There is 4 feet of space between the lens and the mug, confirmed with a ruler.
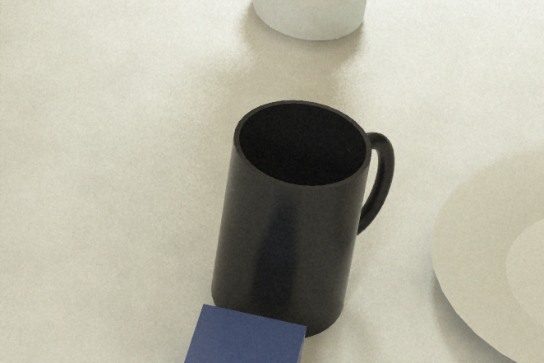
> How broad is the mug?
Approx. 0.2 feet
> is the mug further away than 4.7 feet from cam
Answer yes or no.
No
